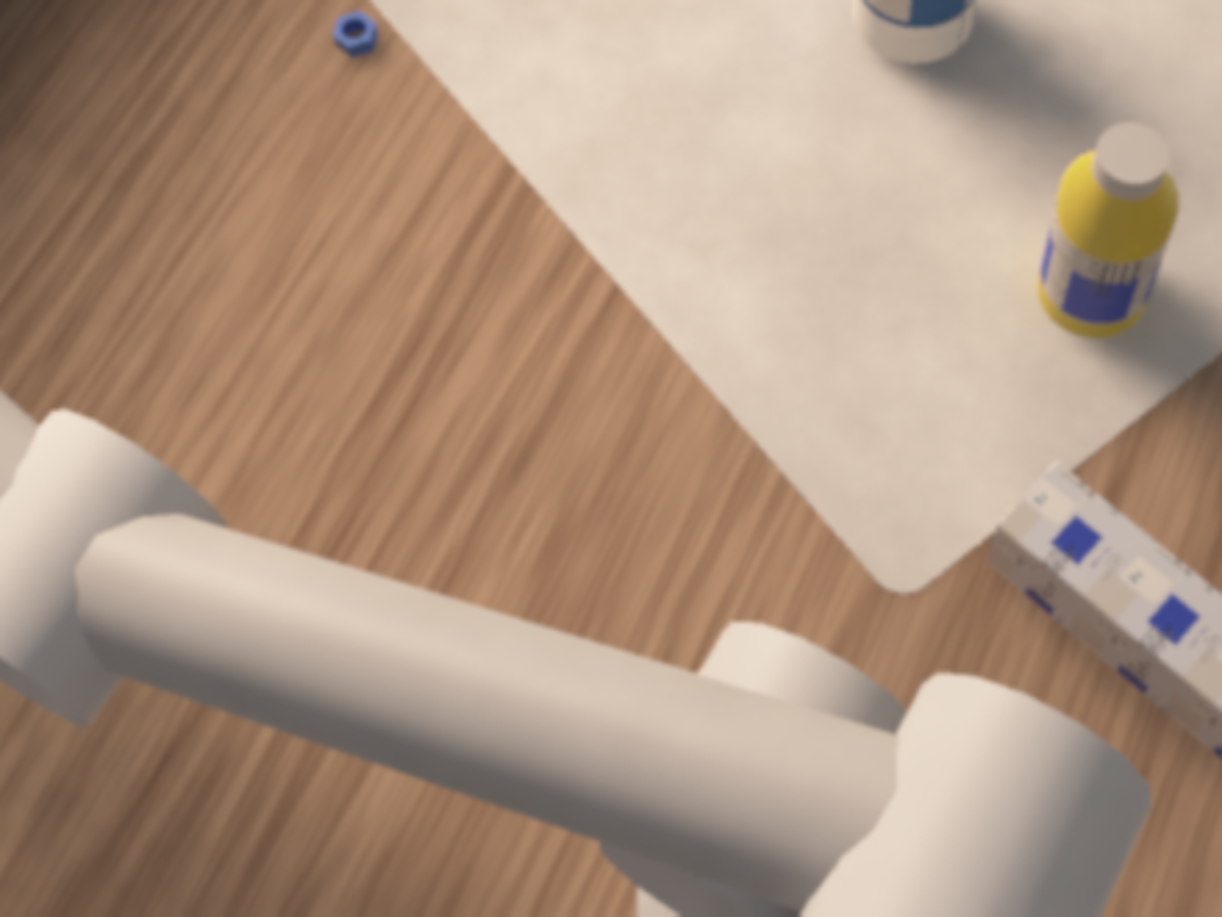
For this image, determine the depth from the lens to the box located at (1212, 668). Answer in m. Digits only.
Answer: 0.819
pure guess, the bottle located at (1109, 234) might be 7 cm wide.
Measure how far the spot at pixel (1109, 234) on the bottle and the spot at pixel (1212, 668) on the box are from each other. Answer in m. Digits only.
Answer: 0.183
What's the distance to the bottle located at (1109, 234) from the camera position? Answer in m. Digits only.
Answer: 0.866
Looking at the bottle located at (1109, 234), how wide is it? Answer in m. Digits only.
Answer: 0.049
